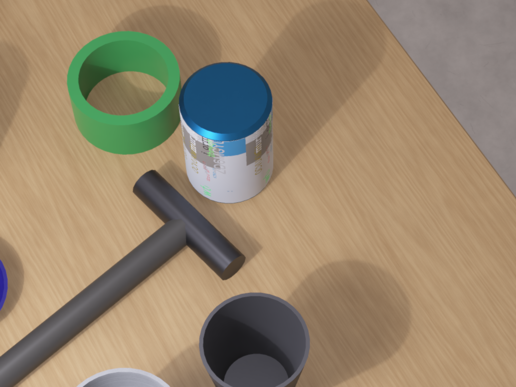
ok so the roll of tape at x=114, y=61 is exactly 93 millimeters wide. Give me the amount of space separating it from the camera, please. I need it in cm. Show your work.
True span ≈ 9.3 cm (from the question)
Edge pixels: (71, 103), (180, 81)
Span in pixels = √((180 - 71)² + (103 - 81)²) = 111 px
Focal length ≈ 1480 px
Distance from the camera = focal length × true span / span in pixels = 1480 × 9.3 / 111 = 124.0 cm
